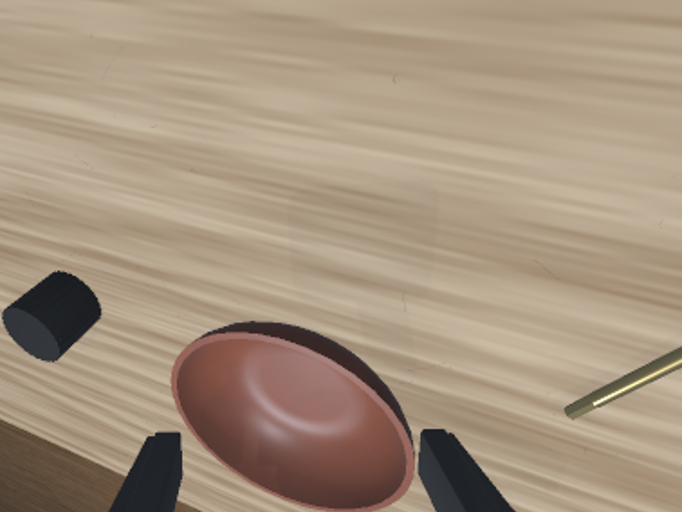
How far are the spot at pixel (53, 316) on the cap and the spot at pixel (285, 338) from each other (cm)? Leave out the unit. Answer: 12.2
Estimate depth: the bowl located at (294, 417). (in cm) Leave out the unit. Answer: 22.6
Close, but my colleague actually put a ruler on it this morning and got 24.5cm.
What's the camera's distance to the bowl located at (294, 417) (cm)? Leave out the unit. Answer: 24.5
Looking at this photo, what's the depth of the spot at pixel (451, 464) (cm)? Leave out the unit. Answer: 12.2
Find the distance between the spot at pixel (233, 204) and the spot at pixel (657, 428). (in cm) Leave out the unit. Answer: 17.6
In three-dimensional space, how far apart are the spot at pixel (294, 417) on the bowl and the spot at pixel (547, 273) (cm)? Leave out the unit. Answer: 14.2
